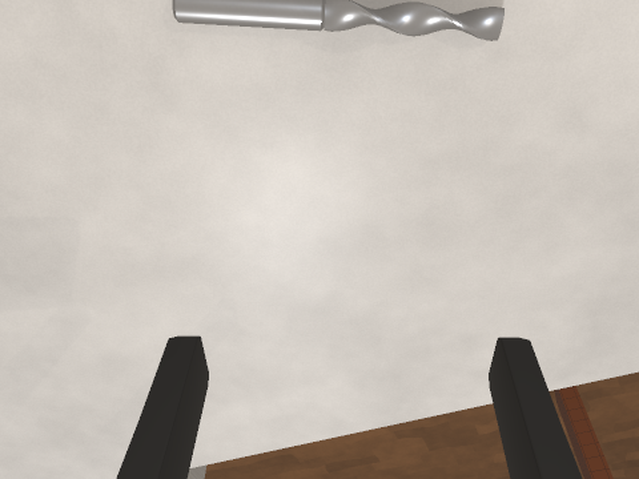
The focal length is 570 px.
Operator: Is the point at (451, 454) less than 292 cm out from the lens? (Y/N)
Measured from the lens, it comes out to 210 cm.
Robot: Y.
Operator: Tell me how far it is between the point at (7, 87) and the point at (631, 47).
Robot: 21 cm.
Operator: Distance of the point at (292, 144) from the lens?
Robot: 21 cm.
